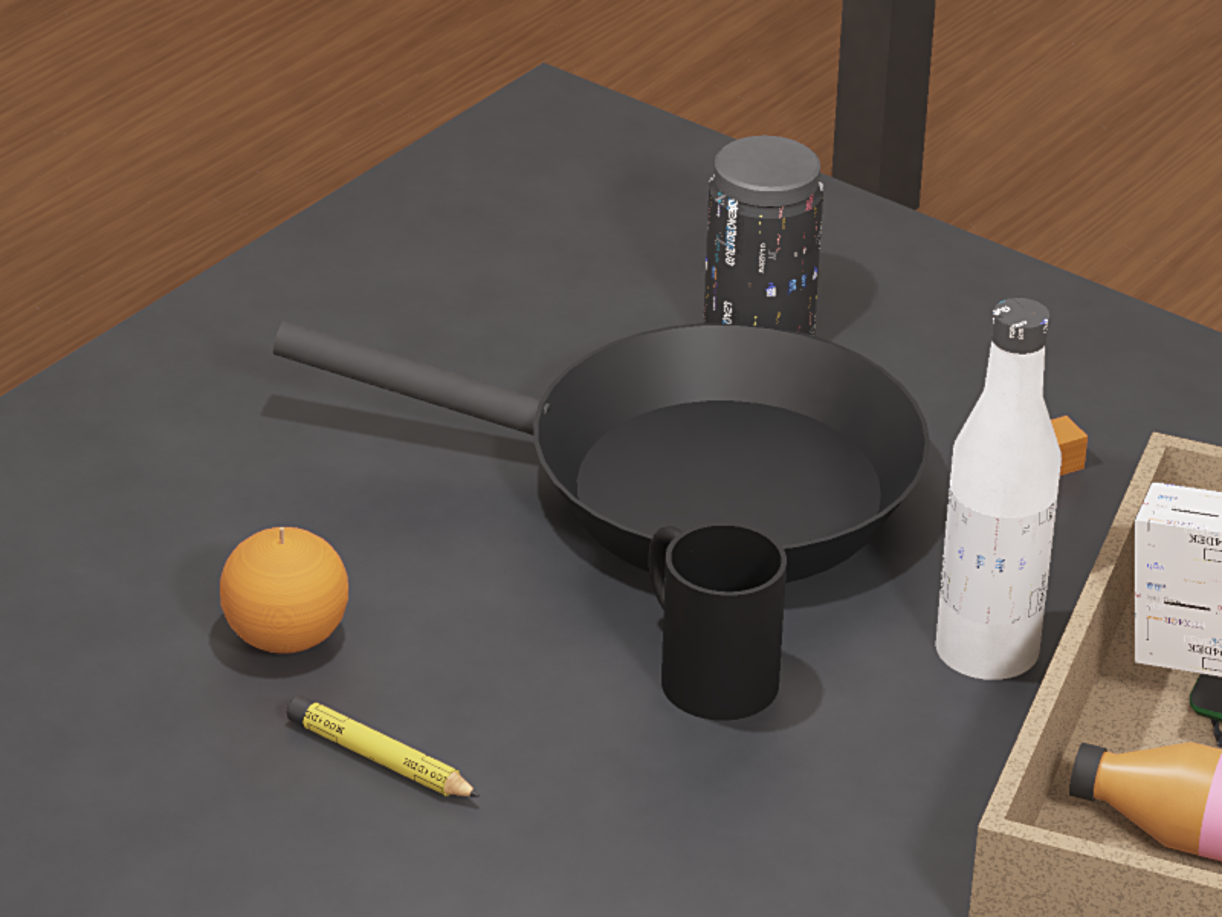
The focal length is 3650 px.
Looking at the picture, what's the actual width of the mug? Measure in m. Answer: ~0.07 meters.
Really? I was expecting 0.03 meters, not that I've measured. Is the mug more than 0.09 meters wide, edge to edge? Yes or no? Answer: No.
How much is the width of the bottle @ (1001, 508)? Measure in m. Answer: ~0.06 meters.
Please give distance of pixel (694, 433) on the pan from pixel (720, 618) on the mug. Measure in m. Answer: ~0.28 meters.
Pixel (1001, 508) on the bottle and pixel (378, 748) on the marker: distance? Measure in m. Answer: ~0.37 meters.
